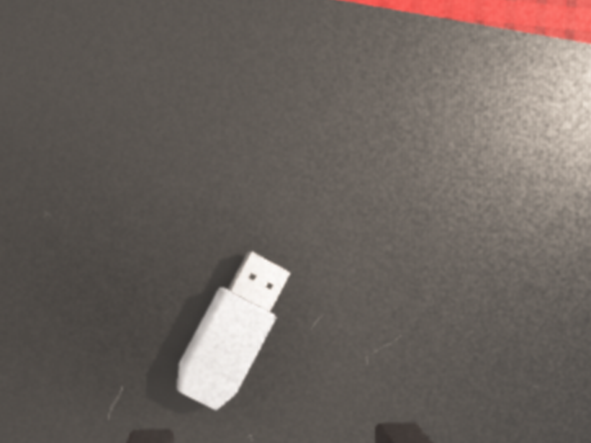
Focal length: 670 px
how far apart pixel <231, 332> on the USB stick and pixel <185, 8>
About 8.7cm.

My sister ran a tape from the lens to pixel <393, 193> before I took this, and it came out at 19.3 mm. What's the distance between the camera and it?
Roughly 19.3cm. The 19.3 mm figure must have the wrong number or unit.

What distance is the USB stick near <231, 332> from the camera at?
Roughly 17.3cm from the viewpoint.

